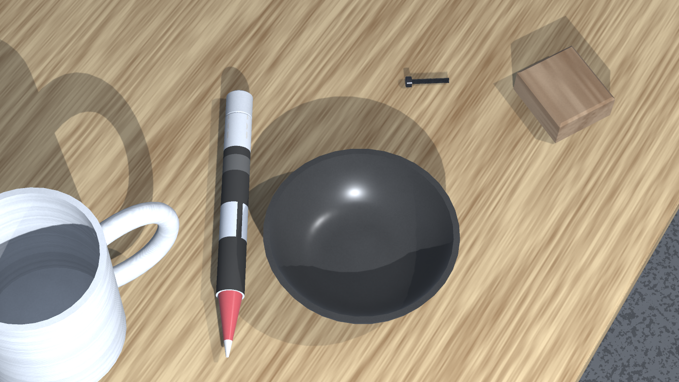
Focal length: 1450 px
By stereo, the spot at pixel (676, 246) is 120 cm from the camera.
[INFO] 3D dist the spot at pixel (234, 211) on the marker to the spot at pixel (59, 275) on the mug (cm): 7.5
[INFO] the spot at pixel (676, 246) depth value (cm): 120
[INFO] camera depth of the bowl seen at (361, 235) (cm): 59.7
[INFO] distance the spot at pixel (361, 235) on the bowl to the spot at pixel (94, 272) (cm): 10.9
